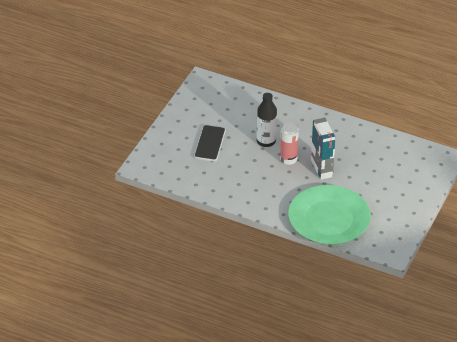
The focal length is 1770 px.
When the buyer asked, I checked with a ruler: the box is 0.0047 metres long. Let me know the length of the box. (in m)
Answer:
Roughly 0.19 metres. The 0.0047 metres figure must have the wrong number or unit.
